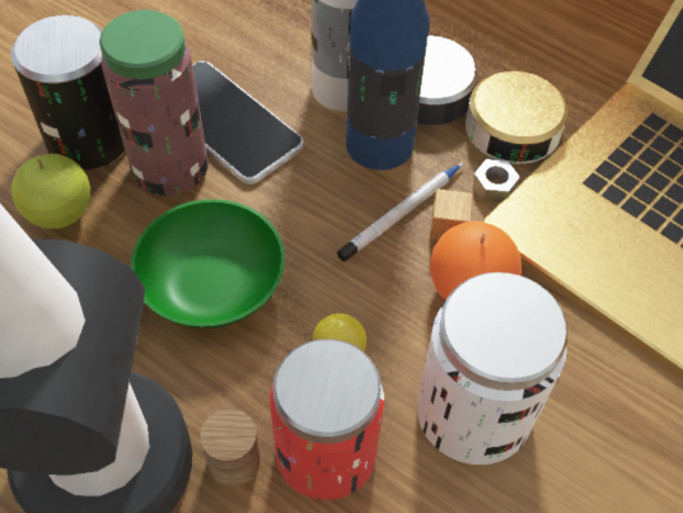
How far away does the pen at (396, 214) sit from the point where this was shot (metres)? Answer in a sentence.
The z-distance from the camera to the pen at (396, 214) is 0.723 m.
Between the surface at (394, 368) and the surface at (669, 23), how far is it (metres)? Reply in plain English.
Straight-line distance, the surface at (669, 23) to the surface at (394, 368): 0.403 m.
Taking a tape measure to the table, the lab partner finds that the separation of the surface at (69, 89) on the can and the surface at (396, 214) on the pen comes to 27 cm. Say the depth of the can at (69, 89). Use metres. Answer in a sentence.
The distance from the camera to the can at (69, 89) is 0.665 m.
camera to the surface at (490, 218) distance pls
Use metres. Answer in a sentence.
Measured from the camera, the surface at (490, 218) is 0.709 m away.
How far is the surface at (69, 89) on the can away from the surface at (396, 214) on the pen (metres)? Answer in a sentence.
The straight-line distance between the surface at (69, 89) on the can and the surface at (396, 214) on the pen is 0.27 m.
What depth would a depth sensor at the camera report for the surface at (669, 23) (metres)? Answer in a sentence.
The range from the camera to the surface at (669, 23) is 0.771 m.
